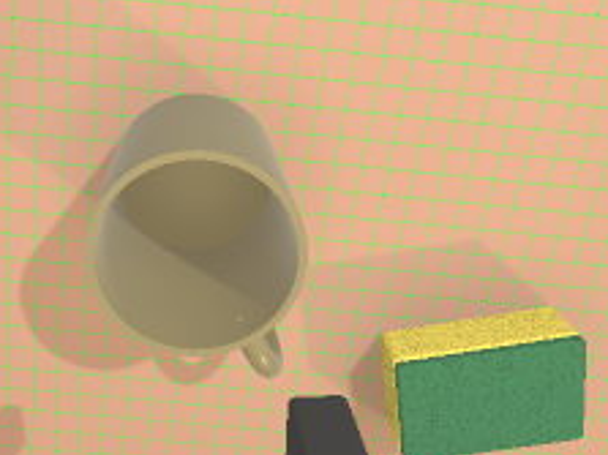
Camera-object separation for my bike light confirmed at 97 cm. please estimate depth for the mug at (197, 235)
I'd say 35 cm.

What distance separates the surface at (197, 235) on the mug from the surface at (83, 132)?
Close to 7 cm.

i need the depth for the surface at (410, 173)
36 cm.

